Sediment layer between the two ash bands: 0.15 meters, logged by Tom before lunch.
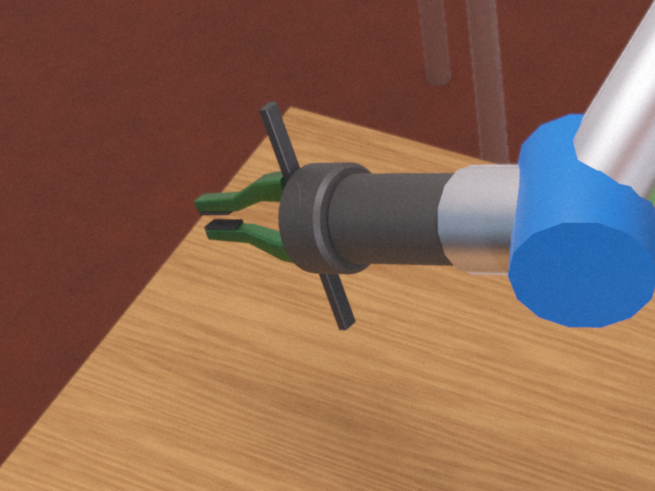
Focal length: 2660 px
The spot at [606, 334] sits 1.56 meters from the camera.
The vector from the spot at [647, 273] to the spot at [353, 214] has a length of 0.17 meters.
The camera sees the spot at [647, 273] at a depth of 1.24 meters.
